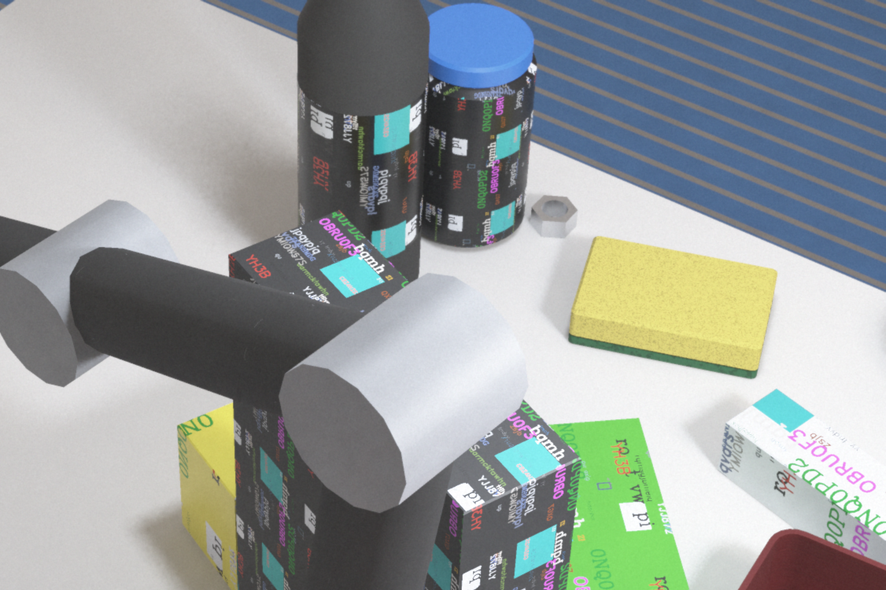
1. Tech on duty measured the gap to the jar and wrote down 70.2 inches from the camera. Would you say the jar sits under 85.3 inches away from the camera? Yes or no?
Yes
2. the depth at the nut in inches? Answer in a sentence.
Seen from the camera, the nut lies at a depth of 74 inches.
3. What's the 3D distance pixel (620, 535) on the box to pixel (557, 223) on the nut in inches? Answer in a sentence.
The 3D distance between pixel (620, 535) on the box and pixel (557, 223) on the nut comes to 16.6 inches.
